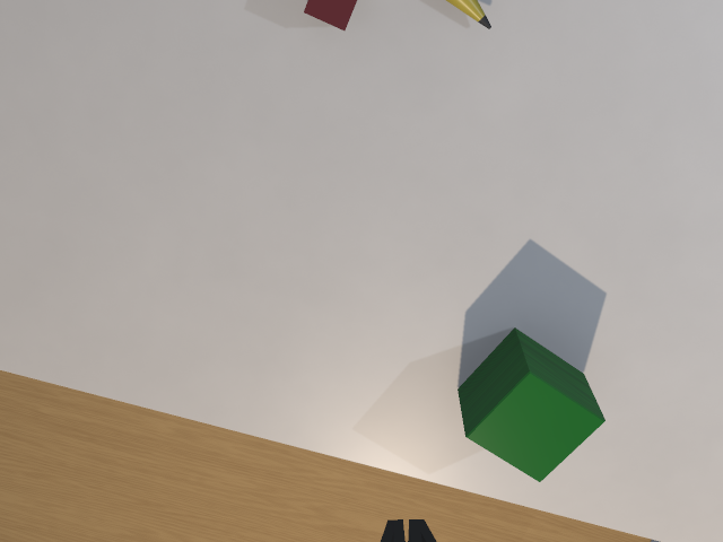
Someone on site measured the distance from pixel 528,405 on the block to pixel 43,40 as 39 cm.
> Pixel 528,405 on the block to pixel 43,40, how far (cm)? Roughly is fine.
39 cm.
